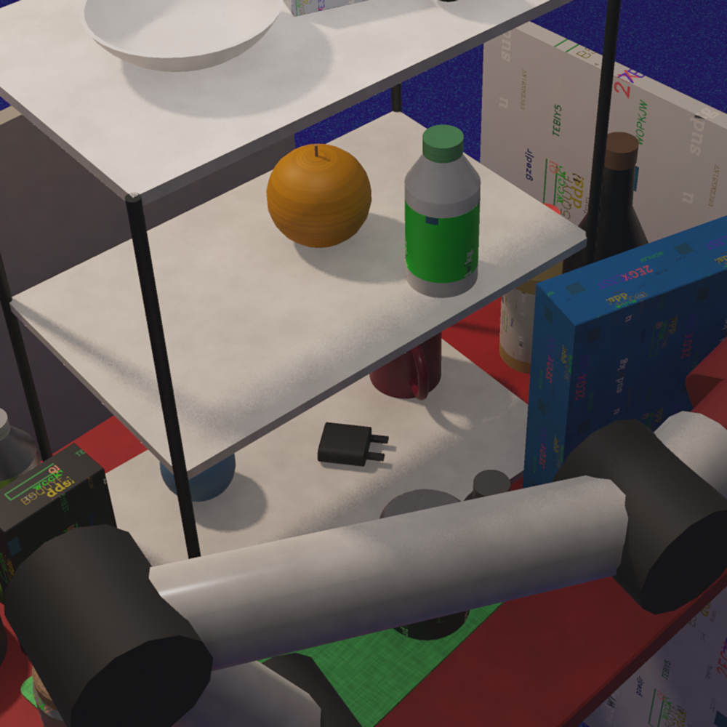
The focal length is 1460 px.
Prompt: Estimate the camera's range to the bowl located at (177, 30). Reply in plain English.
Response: Seen from the camera, the bowl located at (177, 30) lies at a depth of 966 millimetres.

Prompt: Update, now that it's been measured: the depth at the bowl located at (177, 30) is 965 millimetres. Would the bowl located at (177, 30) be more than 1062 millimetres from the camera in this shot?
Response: no

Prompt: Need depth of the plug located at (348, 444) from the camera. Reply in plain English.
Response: In camera coordinates, the plug located at (348, 444) has a depth of 1319 millimetres.

